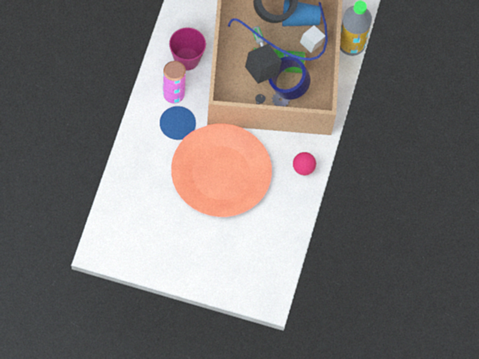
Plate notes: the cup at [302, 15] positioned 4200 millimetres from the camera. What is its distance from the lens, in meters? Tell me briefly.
From what you told me, 4.2 m.
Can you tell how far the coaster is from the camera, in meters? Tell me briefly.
That's 4.14 m.
